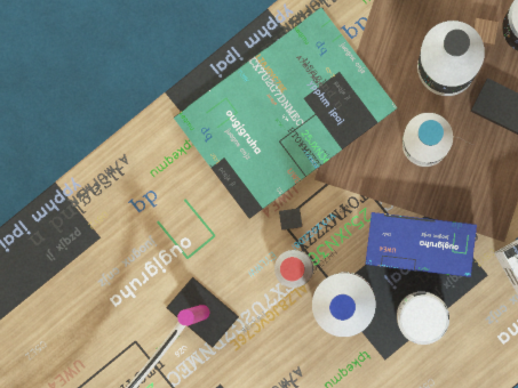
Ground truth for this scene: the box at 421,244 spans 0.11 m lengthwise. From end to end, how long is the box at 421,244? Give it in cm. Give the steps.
Actual size ≈ 11.0 cm (from the question)
So the length is 11.0 cm.
